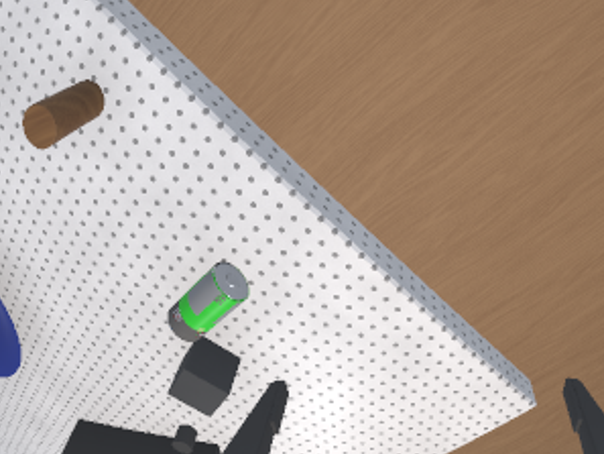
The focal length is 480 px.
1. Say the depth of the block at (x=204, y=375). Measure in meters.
Around 0.285 meters.
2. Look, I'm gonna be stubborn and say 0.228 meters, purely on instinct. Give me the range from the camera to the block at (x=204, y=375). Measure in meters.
Around 0.285 meters.
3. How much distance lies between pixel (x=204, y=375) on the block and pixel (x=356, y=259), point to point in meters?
Around 0.121 meters.
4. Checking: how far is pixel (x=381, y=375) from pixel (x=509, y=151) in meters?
Around 0.672 meters.
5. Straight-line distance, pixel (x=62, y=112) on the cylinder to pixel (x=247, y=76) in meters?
Around 0.689 meters.
